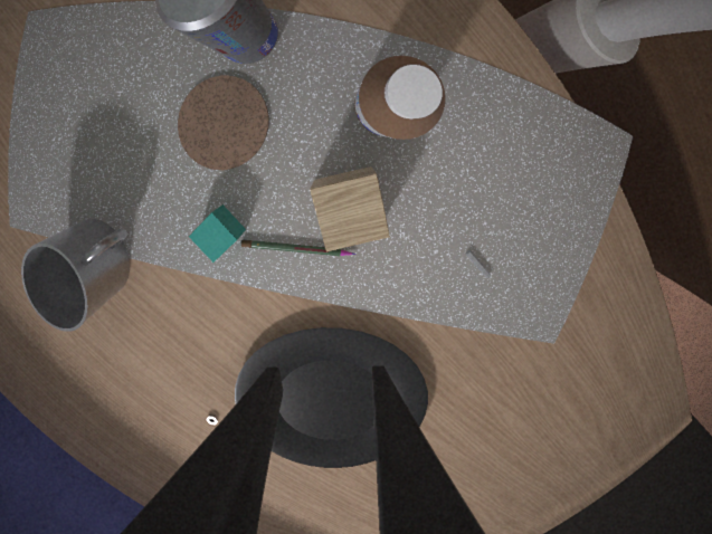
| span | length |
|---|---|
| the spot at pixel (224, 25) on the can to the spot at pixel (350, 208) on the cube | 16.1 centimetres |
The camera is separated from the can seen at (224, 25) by 16.9 centimetres.
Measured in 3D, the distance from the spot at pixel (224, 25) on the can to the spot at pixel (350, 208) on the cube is 16.1 centimetres.
